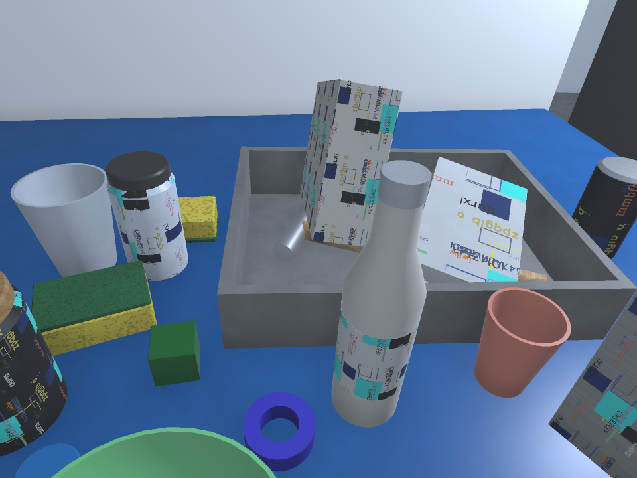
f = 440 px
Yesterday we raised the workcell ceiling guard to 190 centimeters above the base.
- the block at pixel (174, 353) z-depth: 38.2 centimeters
